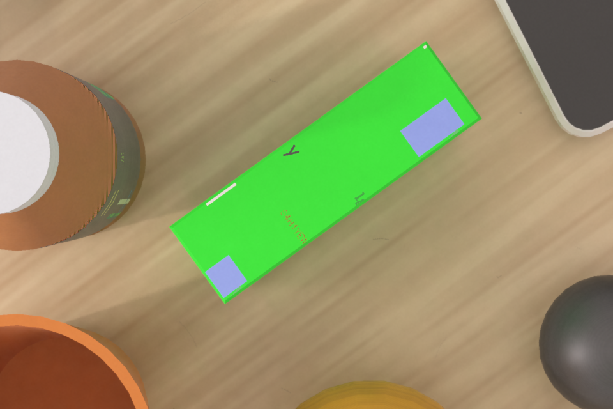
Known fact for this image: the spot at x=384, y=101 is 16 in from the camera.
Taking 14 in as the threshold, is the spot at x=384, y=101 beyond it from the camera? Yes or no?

Yes.

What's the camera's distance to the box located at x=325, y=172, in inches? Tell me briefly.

16 in.

